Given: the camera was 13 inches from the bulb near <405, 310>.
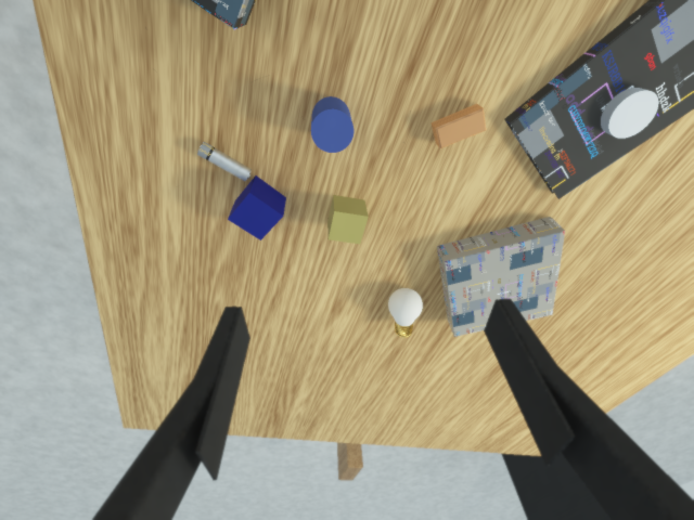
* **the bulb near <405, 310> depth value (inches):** 13
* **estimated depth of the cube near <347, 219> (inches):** 10.5
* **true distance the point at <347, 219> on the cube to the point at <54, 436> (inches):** 81.3
